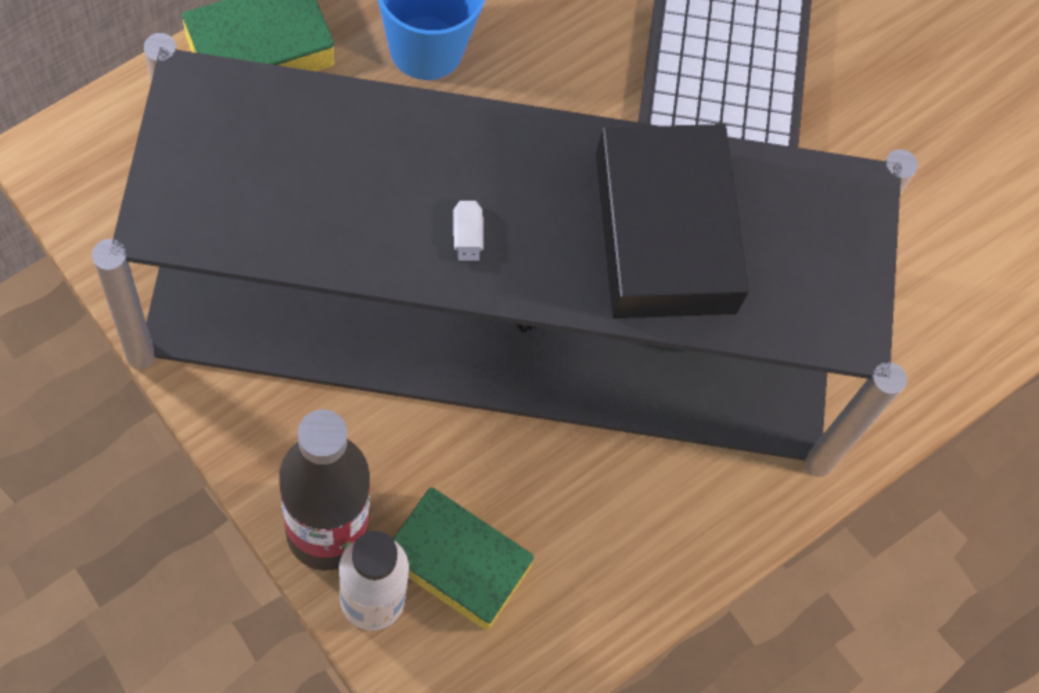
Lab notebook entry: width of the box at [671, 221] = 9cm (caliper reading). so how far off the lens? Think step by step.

True size = 9.0 cm (as stated)
Opposite edges: (603, 227), (738, 213)
Size in pixels = √((738 − 603)² + (227 − 213)²) = 136 px
Focal length ≈ 1770 px
Depth = focal length × true size / size in pixels = 1770 × 9.0 / 136 = 117.1 cm
